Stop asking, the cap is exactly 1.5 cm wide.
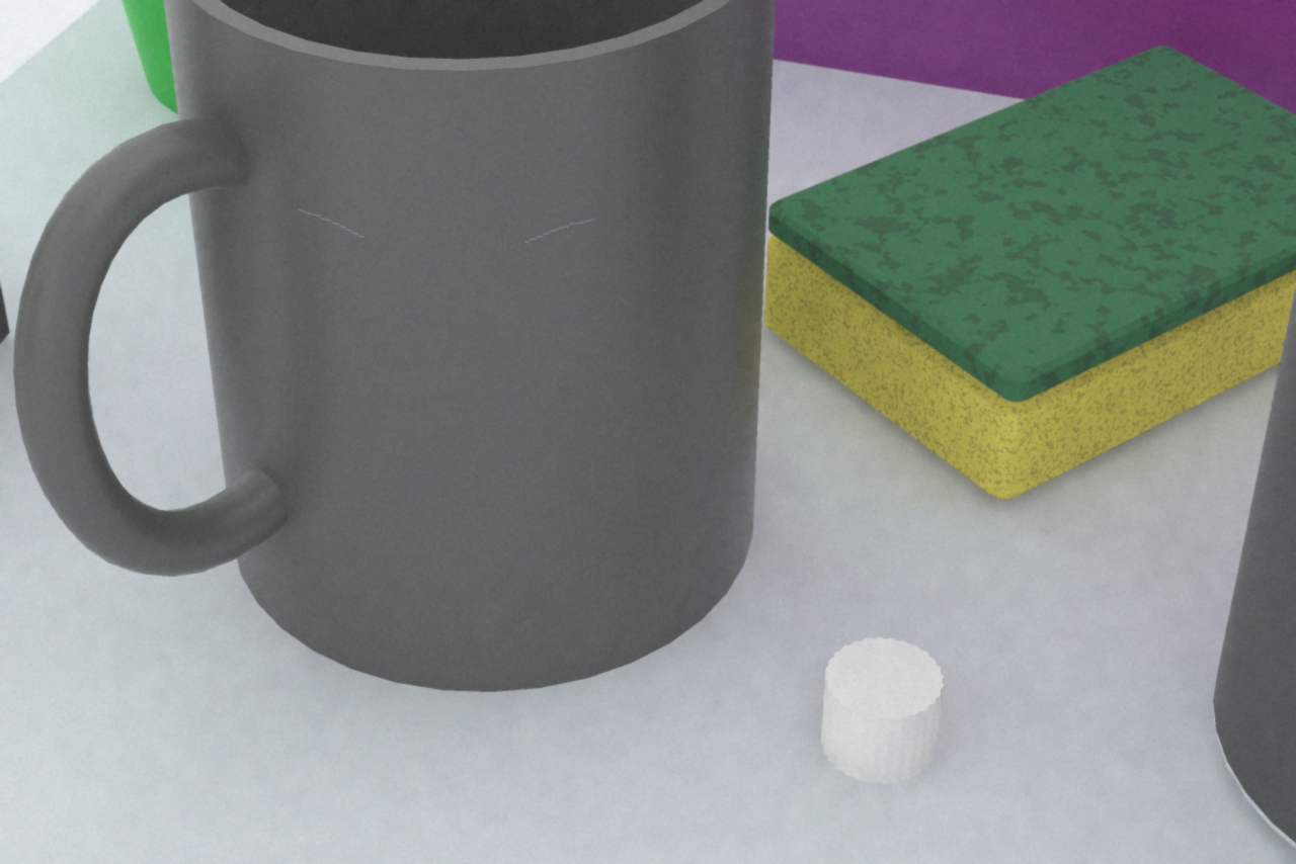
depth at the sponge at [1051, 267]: 37 cm
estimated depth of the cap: 31.3 cm
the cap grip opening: 1.5 cm
